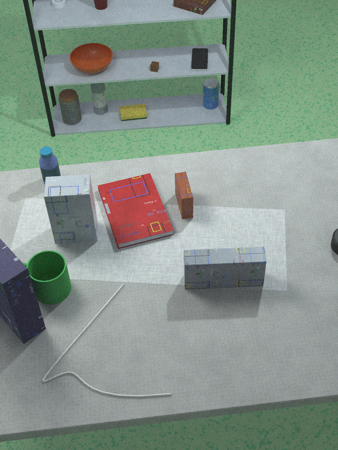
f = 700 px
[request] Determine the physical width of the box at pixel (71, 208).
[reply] Around 0.11 meters across.
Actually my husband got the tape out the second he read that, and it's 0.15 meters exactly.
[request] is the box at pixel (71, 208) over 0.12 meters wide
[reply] yes
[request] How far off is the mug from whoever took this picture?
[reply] The camera is 2.11 meters from the mug.
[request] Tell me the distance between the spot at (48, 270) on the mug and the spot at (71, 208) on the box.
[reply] It comes to 0.2 meters.
